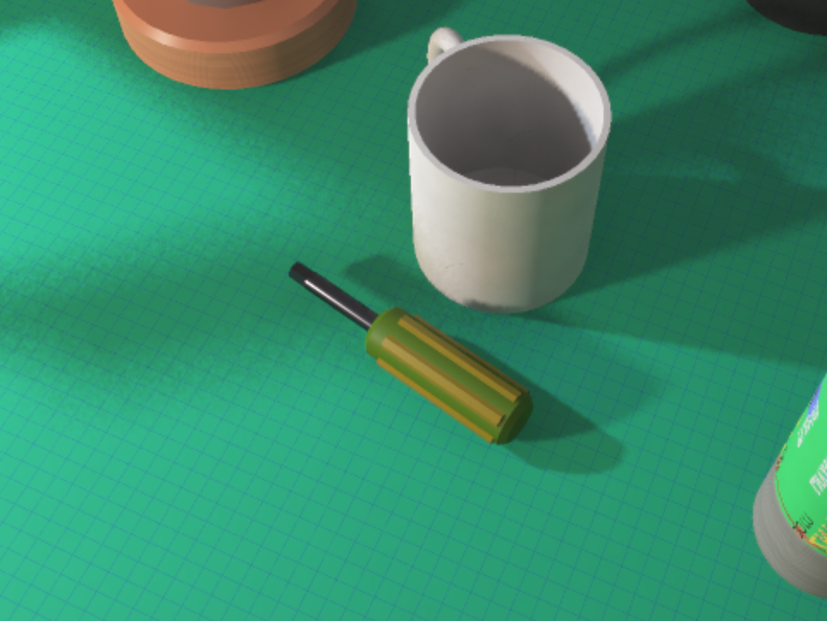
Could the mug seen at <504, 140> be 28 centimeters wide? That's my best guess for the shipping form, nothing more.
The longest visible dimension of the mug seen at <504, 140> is 12.2 centimeters.
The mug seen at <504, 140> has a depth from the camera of 55.8 centimeters.
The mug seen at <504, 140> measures 7.7 centimeters across.
